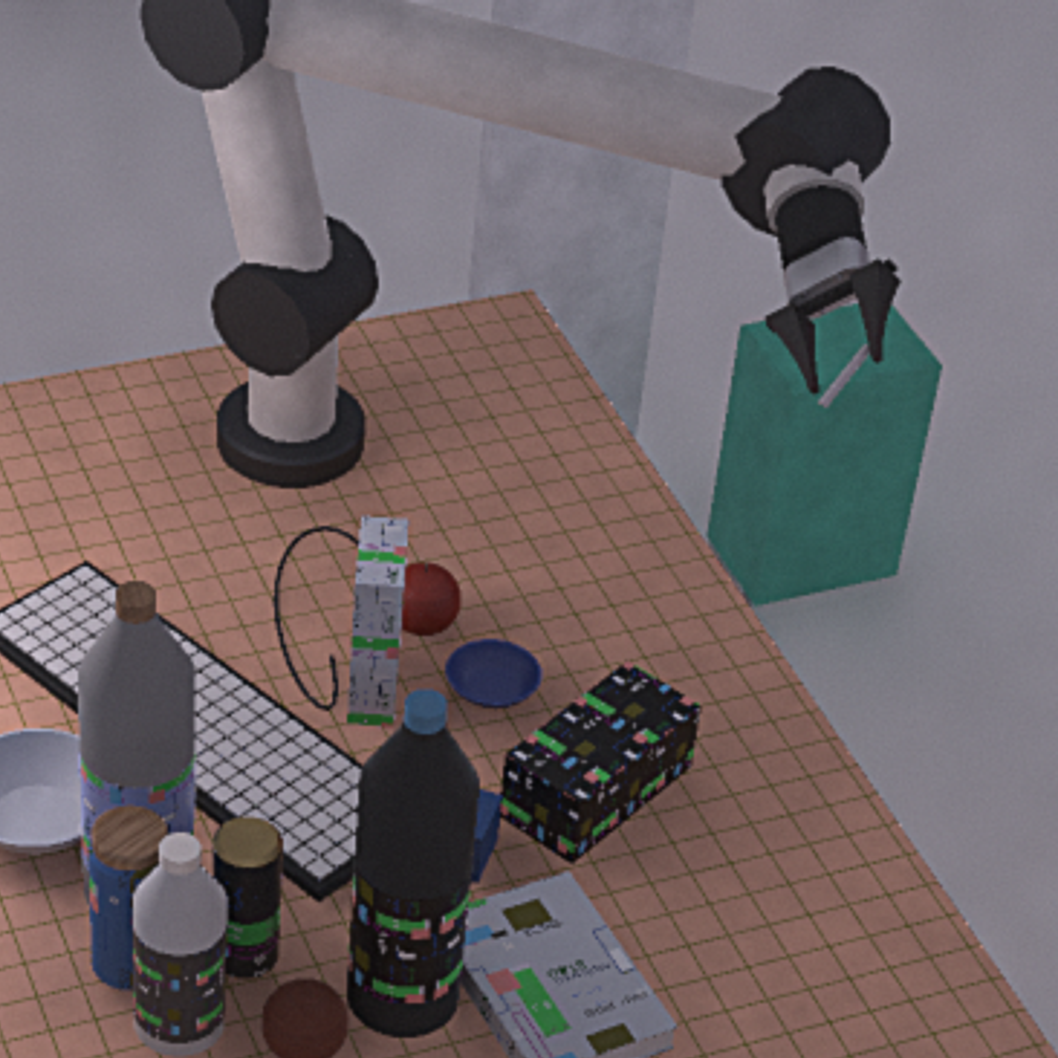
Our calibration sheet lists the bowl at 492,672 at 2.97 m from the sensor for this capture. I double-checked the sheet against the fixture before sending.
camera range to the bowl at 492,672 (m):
2.97
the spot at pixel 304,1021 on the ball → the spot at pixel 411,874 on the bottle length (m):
0.17
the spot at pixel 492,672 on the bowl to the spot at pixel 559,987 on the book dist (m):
0.44
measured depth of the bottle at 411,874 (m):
2.48
